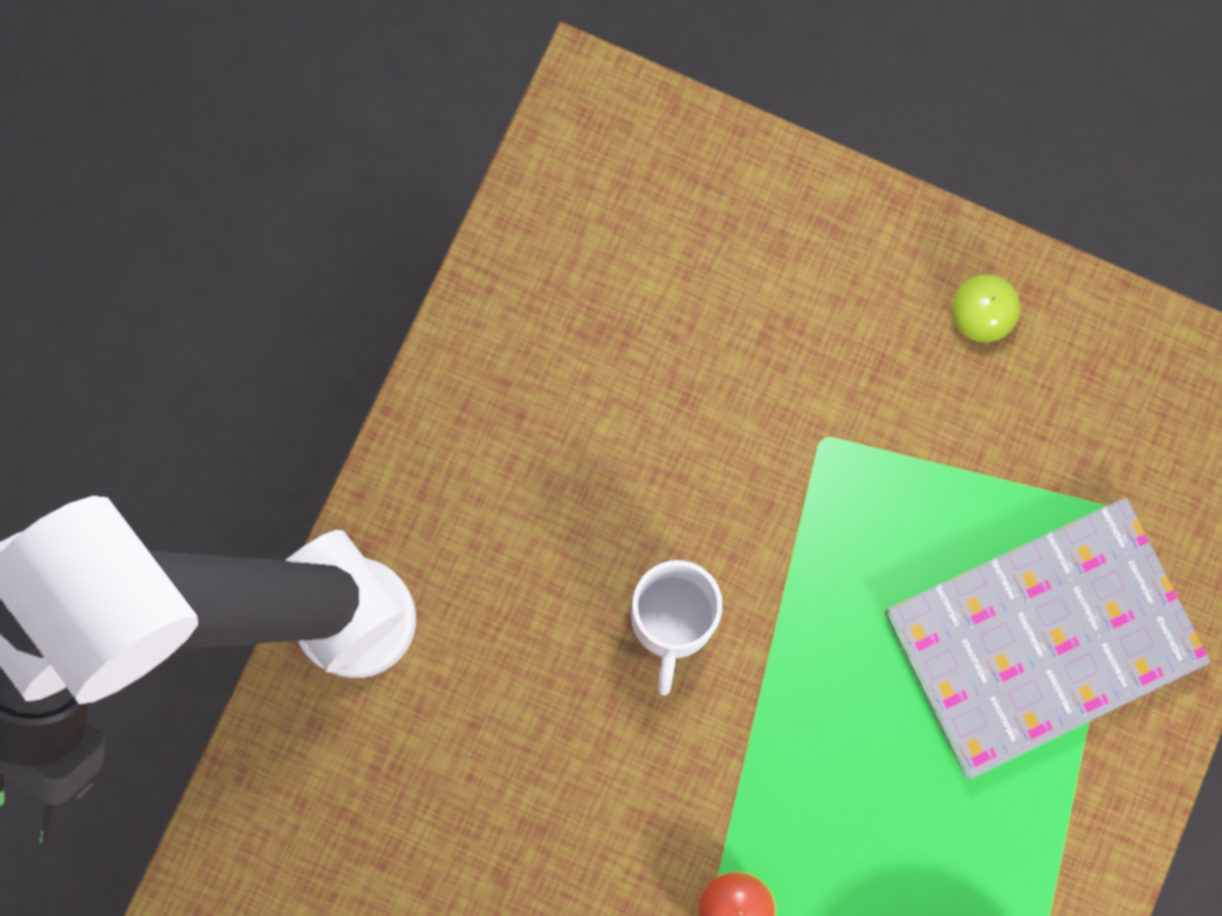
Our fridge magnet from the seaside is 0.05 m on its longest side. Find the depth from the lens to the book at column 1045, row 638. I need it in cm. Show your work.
Actual size ≈ 24.2 cm
Opposite edges: (924, 696), (1166, 578)
Size in the image = sqrt((1166 - 924)^2 + (696 - 578)^2) = 269 px
Focal length ≈ 1740 px
Depth = focal length * actual size / size in the image = 1740 * 24.2 / 269 = 156.5 cm
